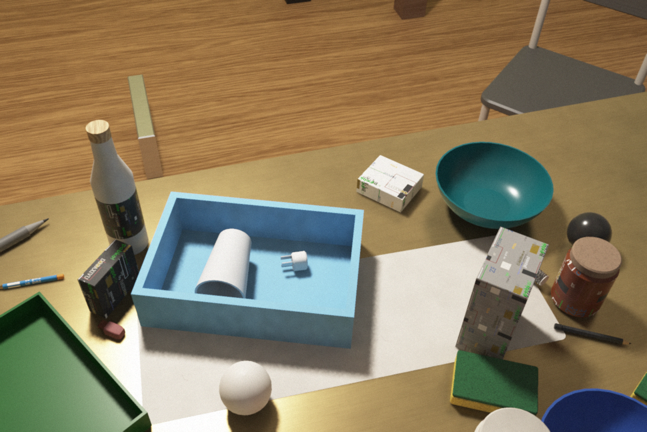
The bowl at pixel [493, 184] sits 1.153m from the camera.
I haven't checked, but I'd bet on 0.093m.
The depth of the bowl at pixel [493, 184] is 1.153m.
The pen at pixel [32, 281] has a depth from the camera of 0.977m.
